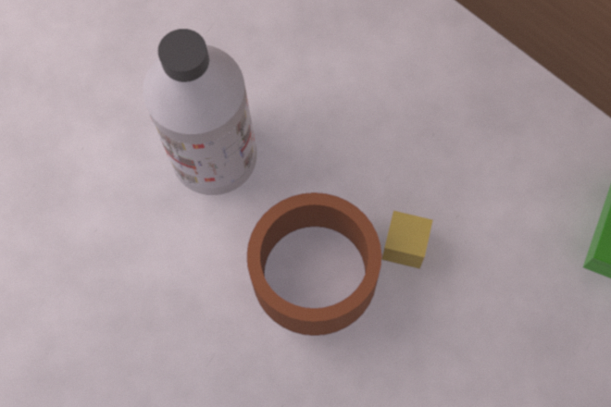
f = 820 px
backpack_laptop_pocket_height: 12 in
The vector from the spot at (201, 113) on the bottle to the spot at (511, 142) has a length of 10.3 in.
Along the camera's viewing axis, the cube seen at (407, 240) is 23.4 in out.
